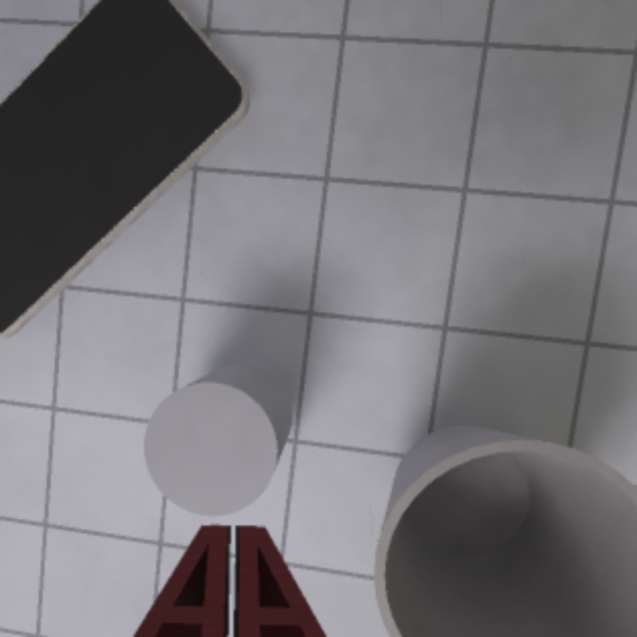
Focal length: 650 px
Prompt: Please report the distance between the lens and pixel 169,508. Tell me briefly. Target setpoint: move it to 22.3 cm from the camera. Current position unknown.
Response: Approximately 26.6 cm.

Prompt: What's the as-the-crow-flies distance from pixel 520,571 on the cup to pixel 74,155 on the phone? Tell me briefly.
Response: I get 23.3 cm.

